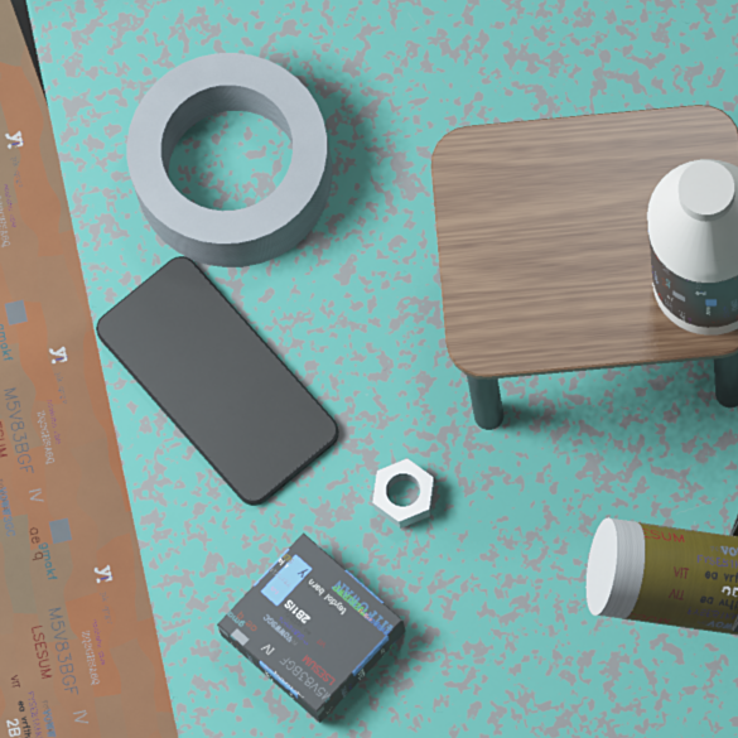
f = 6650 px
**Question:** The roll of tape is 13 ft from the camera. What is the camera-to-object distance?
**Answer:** 13 ft.

